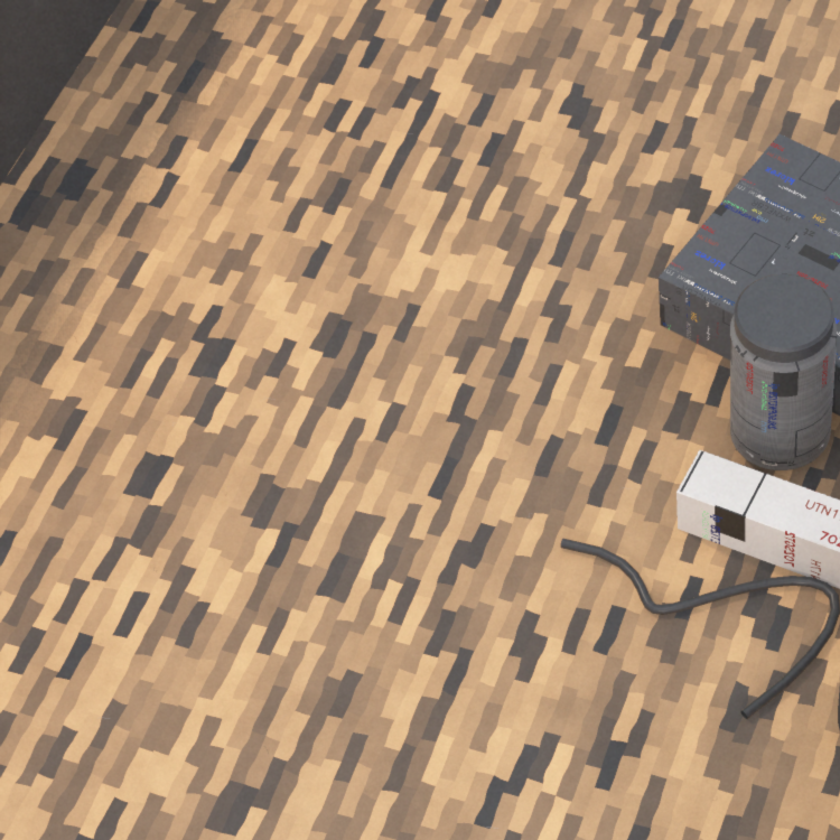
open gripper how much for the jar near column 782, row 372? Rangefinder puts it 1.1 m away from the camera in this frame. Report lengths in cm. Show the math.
Depth ≈ 110.0 cm (from the question)
Edge pixels: (730, 372), (833, 372)
Size in the image = 833 - 730 = 103 px
Focal length ≈ 2170 px
Real size = depth × size in the image / focal length = 110.0 × 103 / 2170 = 5.2 cm
